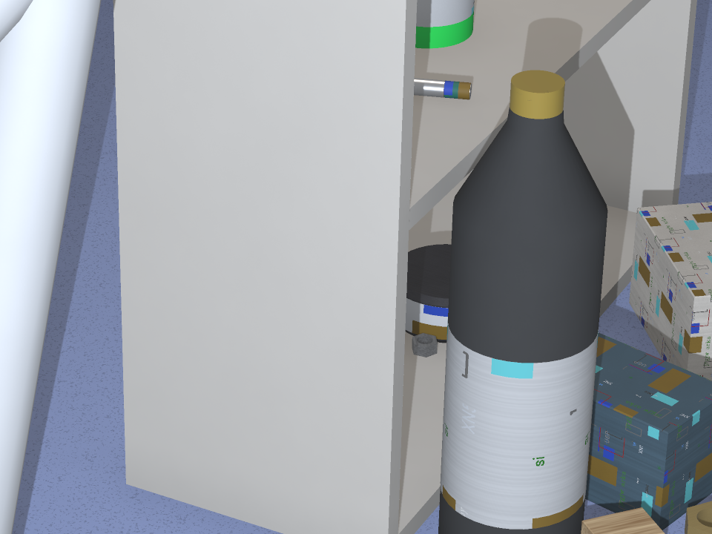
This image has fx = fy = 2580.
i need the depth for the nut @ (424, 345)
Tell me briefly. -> That's 1.7 m.
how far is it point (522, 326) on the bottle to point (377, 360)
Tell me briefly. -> Around 0.1 m.
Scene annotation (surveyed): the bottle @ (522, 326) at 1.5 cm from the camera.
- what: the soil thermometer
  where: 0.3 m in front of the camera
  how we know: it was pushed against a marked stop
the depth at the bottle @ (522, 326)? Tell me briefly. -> That 1.5 cm doesn't fit this picture. I'd estimate 1.5 m.
